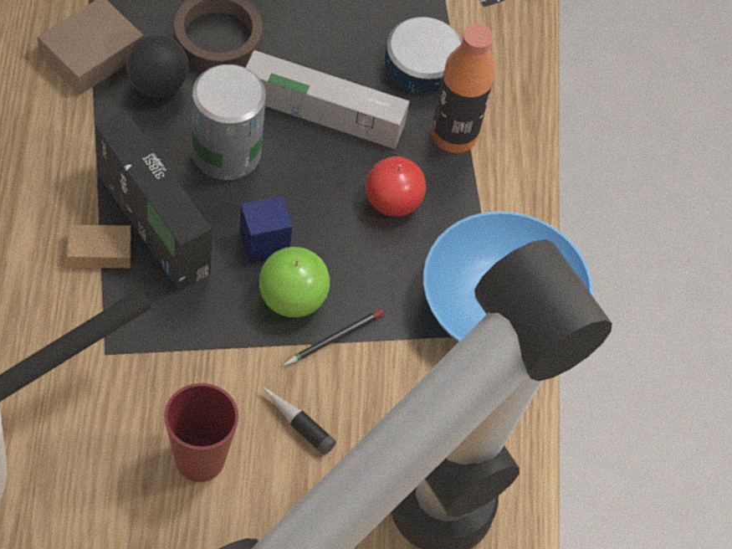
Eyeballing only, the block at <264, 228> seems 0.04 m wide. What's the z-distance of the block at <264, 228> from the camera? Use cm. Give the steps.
Actual span ≈ 5.4 cm
Endpoints: (240, 234), (291, 223)
Span in the image = √((291 − 240)² + (234 − 223)²) = 52 px
Focal length ≈ 1760 px
Distance = focal length × actual span / span in the image = 1760 × 5.4 / 52 = 182.8 cm
